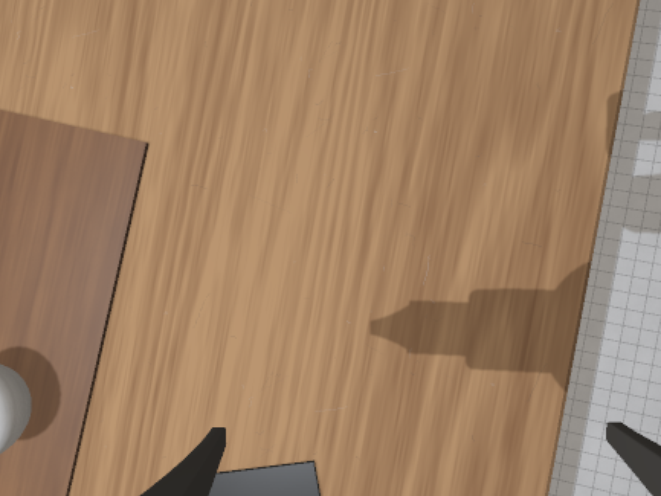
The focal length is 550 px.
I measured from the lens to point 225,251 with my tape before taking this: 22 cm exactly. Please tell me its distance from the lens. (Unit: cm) 22 cm
